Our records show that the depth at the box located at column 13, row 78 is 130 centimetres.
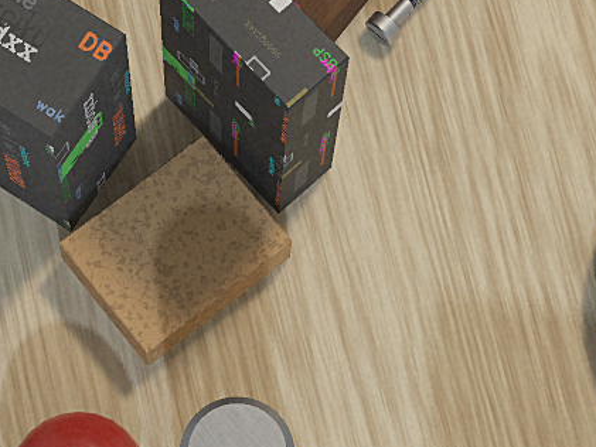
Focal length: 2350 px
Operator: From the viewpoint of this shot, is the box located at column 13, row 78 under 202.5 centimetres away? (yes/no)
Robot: Yes.
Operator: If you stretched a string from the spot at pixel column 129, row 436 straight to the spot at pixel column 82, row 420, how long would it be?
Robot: Roughly 3.1 centimetres.
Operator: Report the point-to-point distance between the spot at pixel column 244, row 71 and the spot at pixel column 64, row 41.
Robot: Roughly 10.2 centimetres.
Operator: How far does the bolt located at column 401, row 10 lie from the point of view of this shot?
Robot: Roughly 150.8 centimetres.
